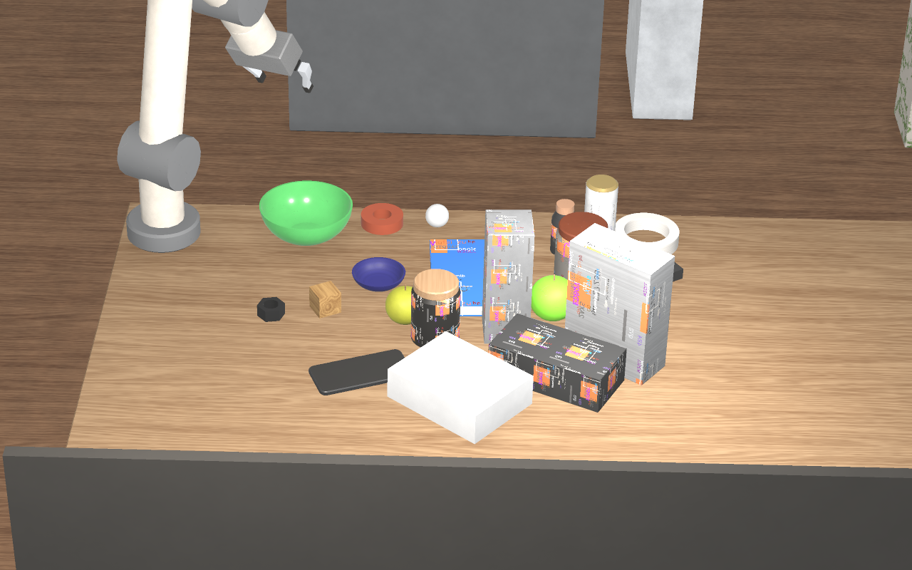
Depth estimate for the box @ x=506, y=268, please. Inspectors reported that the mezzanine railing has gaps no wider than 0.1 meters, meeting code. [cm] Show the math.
Actual span ~ 18.0 cm
Opposite edges: (506, 323), (510, 209)
Span in the image = sqrt((510 - 506)**2 + (323 - 209)**2) = 114 px
Focal length ~ 2200 px
Depth = focal length * actual span / span in the image = 2200 * 18.0 / 114 = 347.4 cm
